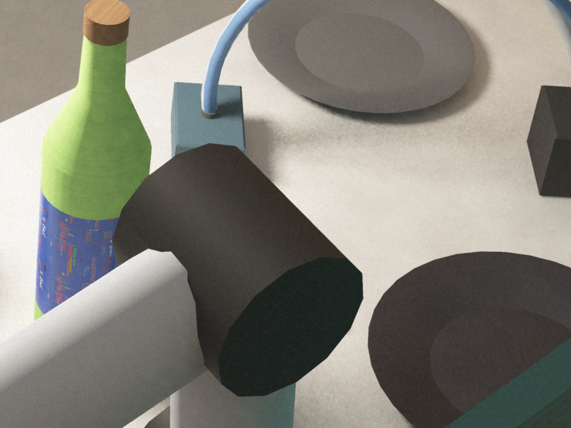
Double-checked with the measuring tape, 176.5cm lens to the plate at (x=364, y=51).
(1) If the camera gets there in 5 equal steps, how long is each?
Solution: 35.3cm
